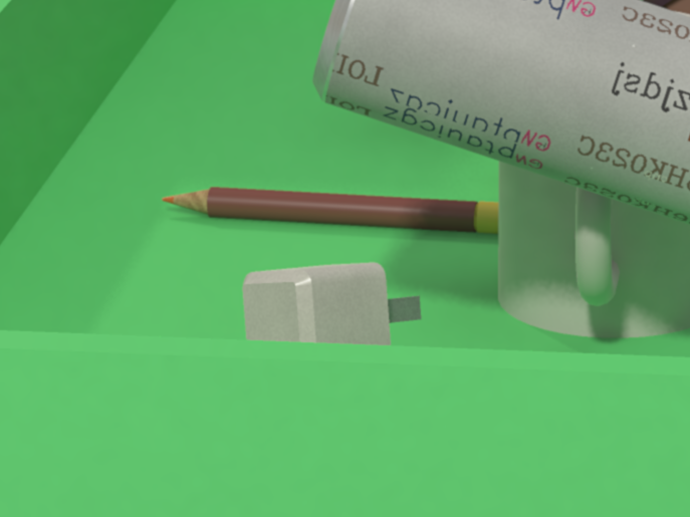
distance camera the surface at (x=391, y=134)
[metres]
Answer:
The depth is 1.195 m.
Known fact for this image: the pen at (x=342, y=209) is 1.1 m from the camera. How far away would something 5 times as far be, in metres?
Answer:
That would be 5.5 m.
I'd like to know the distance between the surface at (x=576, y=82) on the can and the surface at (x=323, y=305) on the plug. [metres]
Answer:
Straight line: 0.092 m.
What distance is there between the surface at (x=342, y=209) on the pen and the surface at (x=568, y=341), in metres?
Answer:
0.122 m
